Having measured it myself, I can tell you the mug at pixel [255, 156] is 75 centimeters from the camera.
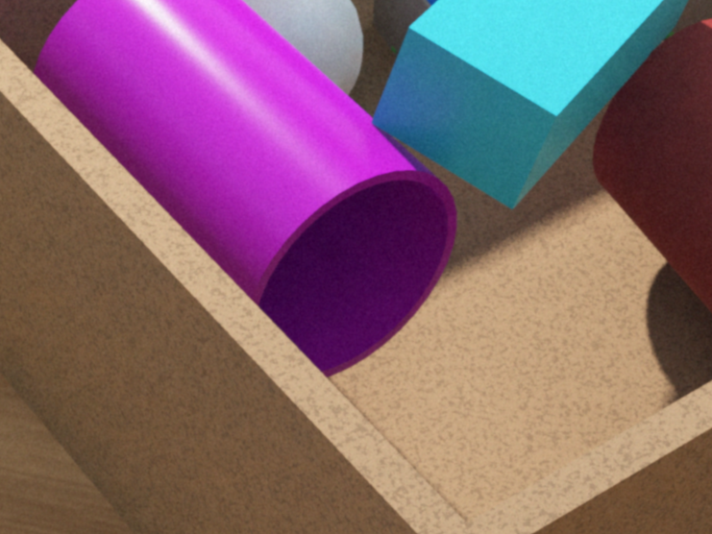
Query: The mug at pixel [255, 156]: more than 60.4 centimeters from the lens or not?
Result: yes
